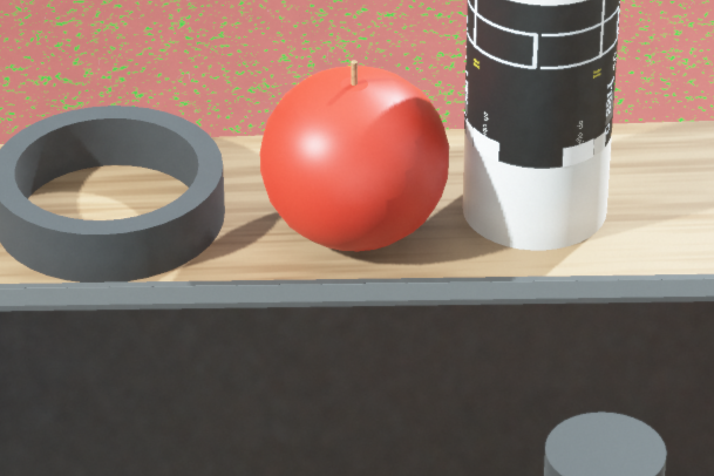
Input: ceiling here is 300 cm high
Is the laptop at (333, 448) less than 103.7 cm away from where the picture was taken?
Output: yes
